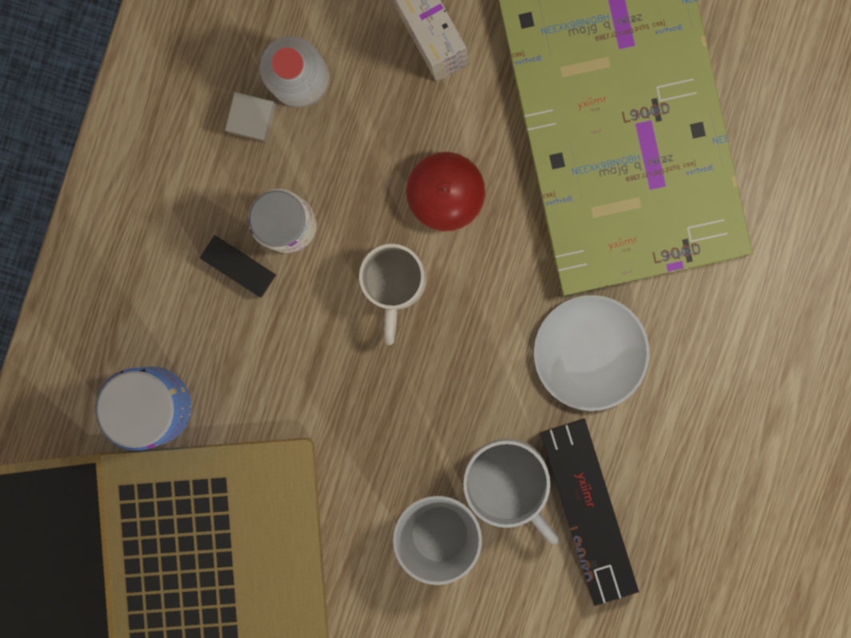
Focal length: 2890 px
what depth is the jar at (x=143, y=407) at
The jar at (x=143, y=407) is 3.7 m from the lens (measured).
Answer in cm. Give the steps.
Depth ≈ 370.0 cm (your figure)
Answer: 370.0 cm
